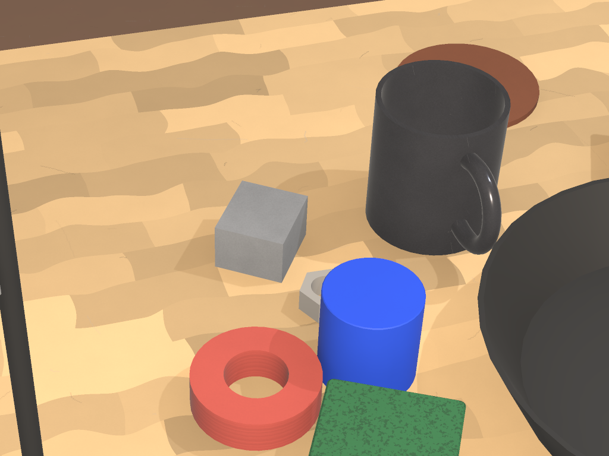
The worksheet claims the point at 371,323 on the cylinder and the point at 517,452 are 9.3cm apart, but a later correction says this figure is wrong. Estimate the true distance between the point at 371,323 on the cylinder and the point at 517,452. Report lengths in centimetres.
9.6cm
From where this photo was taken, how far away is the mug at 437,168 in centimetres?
72.8cm
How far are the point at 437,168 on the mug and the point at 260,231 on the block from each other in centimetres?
10cm
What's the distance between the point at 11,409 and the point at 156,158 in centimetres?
21cm
